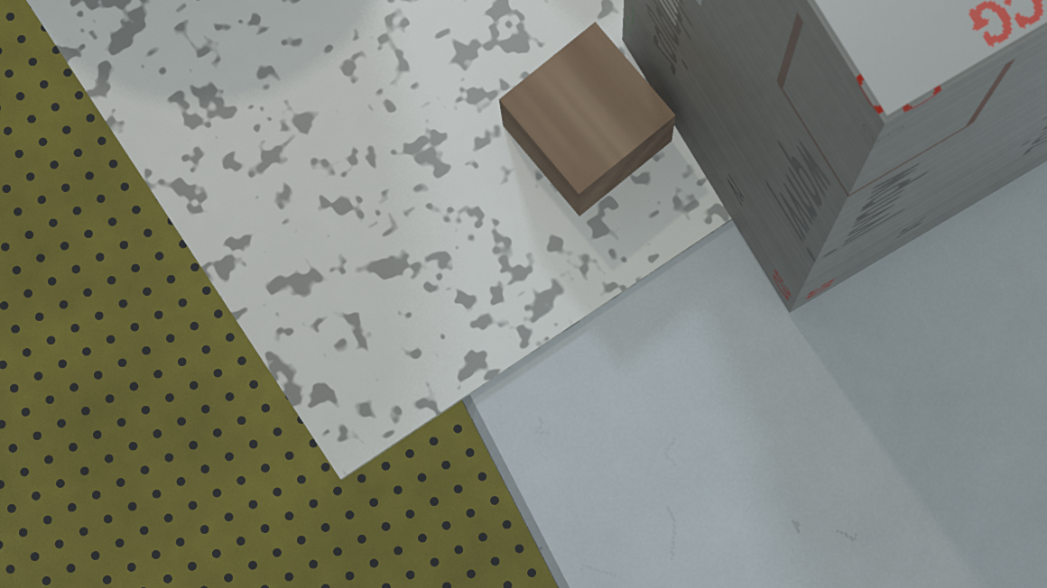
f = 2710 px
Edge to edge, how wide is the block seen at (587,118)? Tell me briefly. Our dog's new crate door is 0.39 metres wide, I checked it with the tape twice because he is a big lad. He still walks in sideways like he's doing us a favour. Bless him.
Width-wise, the block seen at (587,118) comes in at 0.03 metres.
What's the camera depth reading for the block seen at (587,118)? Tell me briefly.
The range from the camera to the block seen at (587,118) is 0.574 metres.
